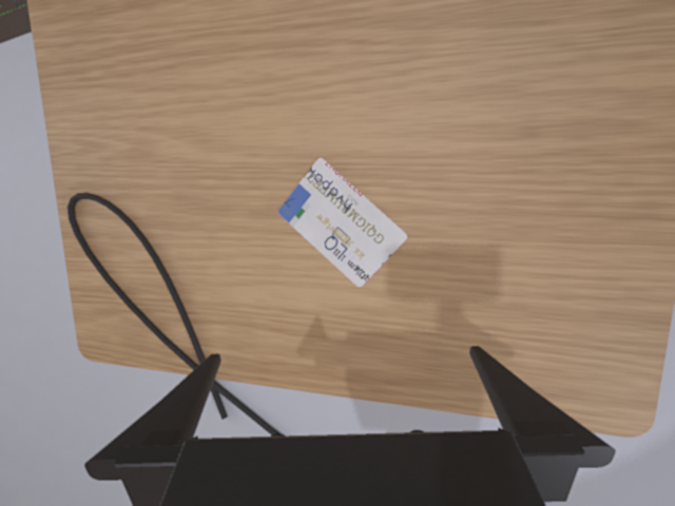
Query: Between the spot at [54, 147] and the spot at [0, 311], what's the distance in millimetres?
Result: 190
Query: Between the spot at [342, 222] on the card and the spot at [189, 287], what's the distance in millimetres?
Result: 148
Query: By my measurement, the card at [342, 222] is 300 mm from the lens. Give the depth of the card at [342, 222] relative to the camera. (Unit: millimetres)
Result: 300
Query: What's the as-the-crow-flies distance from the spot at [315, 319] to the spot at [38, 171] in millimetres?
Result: 294
